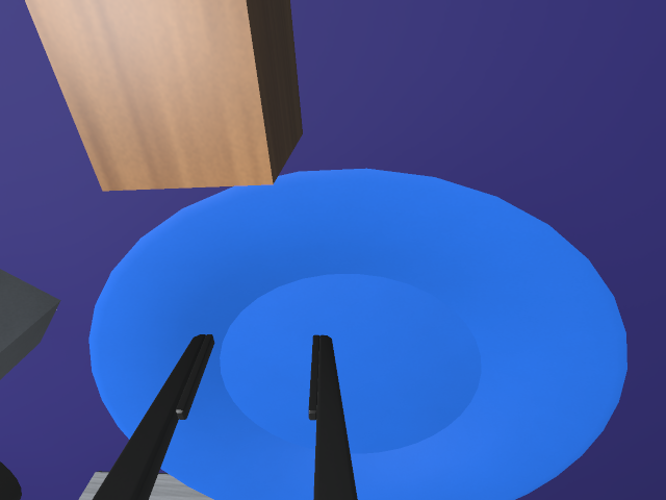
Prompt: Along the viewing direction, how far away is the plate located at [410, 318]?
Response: About 119 millimeters.

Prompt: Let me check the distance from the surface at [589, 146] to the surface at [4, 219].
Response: About 177 millimeters.

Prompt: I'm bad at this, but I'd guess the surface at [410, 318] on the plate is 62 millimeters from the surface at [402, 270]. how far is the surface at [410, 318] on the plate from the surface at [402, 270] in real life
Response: About 22 millimeters.

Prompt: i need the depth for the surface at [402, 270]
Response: About 106 millimeters.

